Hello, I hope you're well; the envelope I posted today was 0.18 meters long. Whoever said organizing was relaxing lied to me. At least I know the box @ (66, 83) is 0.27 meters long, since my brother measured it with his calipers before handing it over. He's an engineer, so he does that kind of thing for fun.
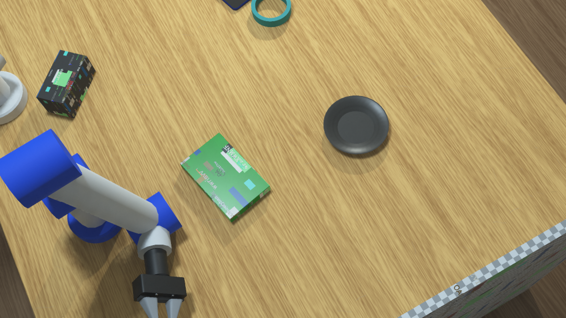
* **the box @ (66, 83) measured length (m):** 0.27
